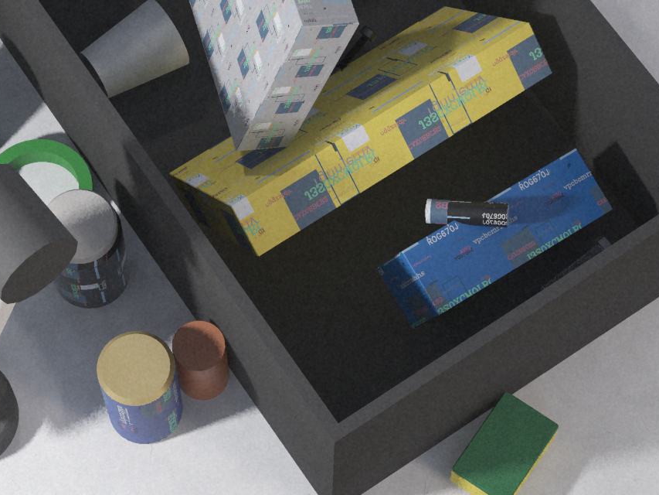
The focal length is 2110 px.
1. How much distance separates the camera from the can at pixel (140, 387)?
Estimated at 176cm.
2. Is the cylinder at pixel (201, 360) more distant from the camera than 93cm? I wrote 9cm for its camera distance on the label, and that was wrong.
Yes.
